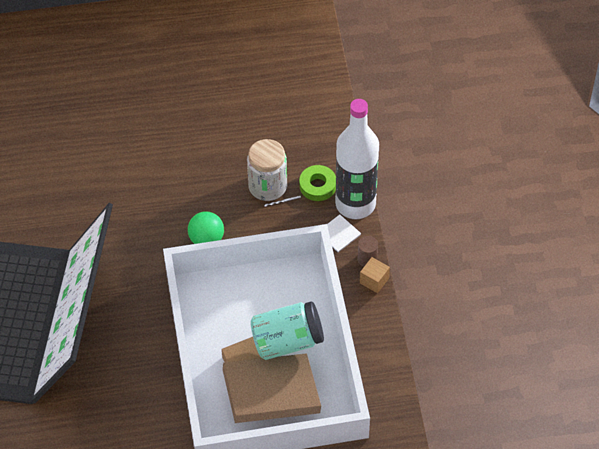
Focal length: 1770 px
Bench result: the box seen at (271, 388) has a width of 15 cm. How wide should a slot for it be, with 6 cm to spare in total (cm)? 21 cm
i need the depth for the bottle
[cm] 315 cm
